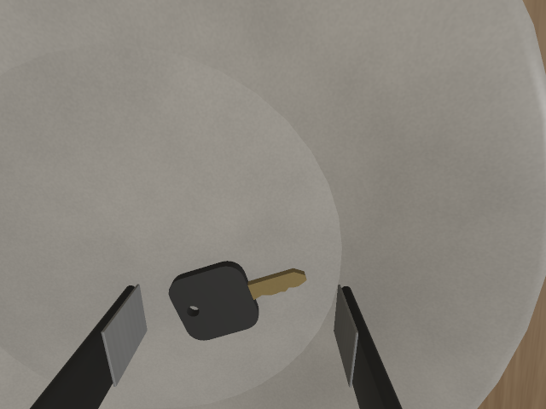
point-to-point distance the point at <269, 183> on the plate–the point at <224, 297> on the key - 39 millimeters
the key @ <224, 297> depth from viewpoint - 91 millimeters
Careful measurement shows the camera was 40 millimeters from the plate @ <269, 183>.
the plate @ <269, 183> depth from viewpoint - 40 millimeters
